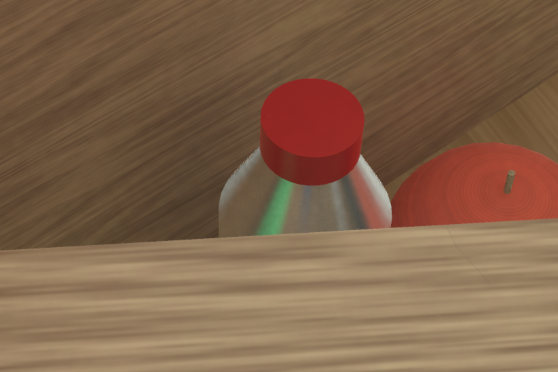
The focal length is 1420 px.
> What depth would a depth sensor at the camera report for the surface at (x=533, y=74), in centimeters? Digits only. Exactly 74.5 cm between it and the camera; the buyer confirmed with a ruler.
74.5
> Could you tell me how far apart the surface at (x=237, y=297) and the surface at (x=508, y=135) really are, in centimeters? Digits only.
48.5
